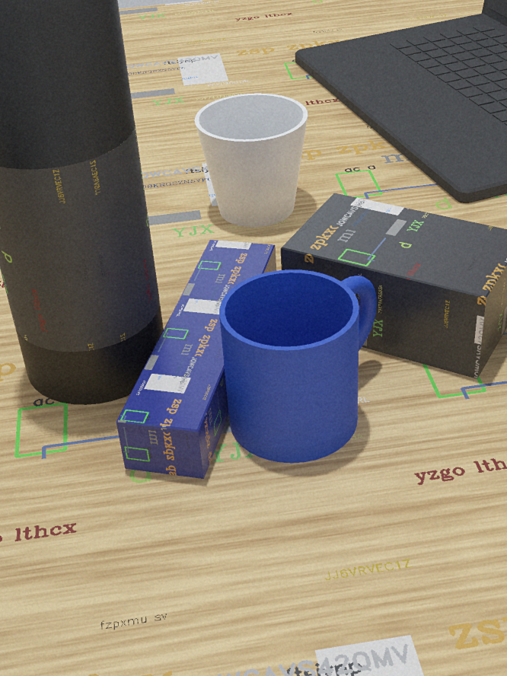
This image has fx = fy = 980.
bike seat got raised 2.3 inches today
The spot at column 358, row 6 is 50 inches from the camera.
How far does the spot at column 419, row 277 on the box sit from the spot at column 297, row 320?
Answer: 3.3 inches
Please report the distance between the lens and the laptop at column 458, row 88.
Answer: The camera is 39.8 inches from the laptop at column 458, row 88.
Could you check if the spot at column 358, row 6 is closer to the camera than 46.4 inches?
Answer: nope
